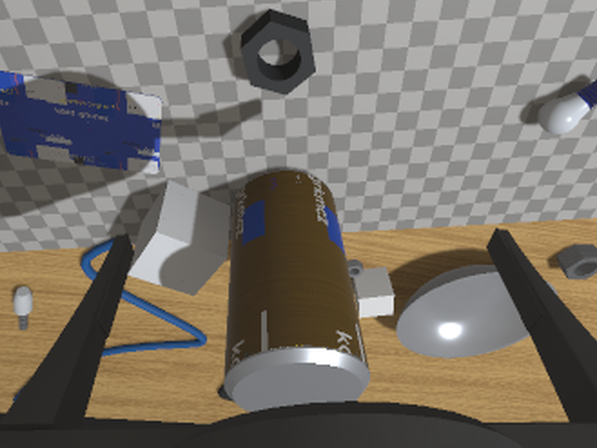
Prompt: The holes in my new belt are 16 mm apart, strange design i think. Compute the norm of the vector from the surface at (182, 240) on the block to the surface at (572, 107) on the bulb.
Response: Approx. 220 mm.

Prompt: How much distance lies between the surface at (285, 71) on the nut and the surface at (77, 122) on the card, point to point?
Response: Approx. 119 mm.

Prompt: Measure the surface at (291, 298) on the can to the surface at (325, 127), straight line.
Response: Approx. 102 mm.

